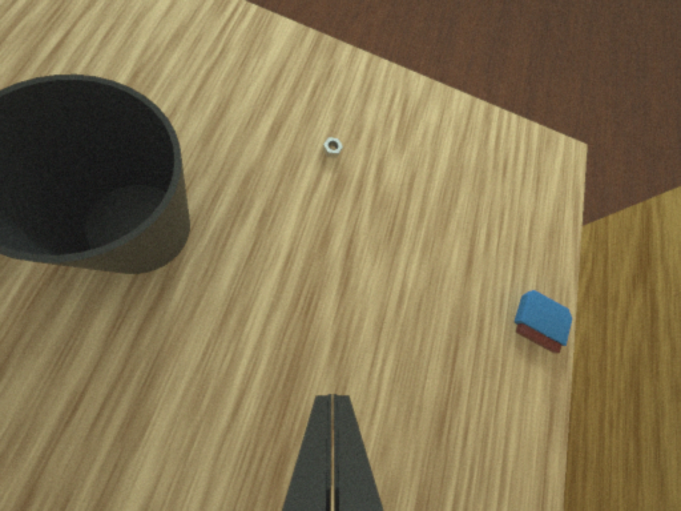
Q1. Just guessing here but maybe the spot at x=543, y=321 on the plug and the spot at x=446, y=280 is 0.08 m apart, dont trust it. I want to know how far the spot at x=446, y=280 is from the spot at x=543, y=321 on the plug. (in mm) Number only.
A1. 76

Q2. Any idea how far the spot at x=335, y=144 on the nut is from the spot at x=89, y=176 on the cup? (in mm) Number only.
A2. 162

